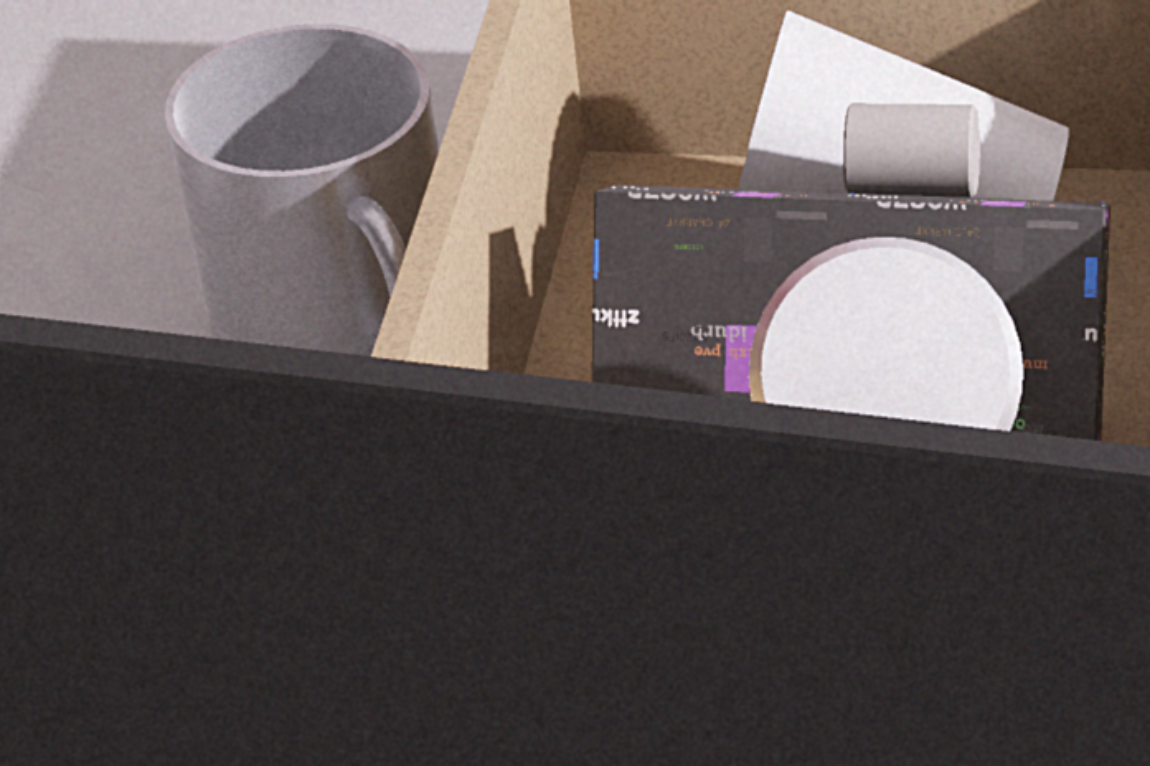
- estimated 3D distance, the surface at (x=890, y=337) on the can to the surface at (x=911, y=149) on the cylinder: 12.1 centimeters.
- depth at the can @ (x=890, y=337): 109.2 centimeters.
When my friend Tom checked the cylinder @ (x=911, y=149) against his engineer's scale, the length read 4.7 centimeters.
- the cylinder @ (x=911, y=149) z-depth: 121.9 centimeters.
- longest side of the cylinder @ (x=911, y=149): 4.7 centimeters.
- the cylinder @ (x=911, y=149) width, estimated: 3.1 centimeters.
